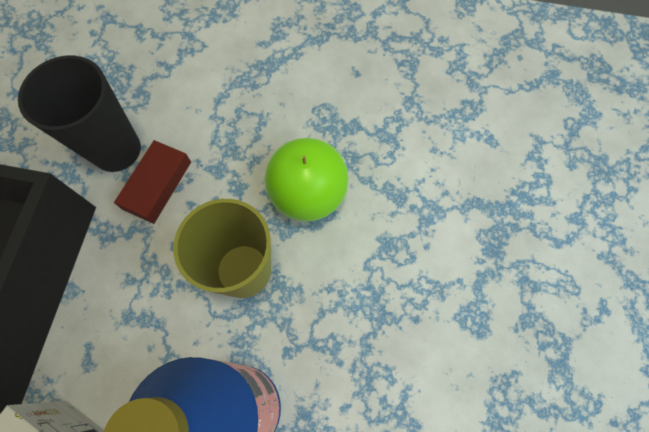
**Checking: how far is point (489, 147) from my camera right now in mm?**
448

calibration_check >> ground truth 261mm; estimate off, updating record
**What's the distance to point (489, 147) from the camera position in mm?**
261

